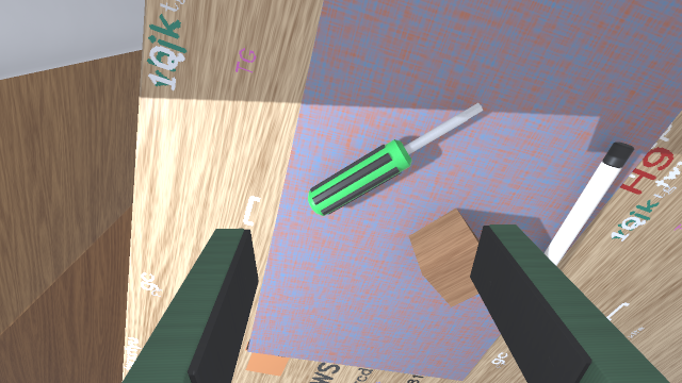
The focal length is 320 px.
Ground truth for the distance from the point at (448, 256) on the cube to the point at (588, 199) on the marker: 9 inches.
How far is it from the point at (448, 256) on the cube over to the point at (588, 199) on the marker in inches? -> 9 inches
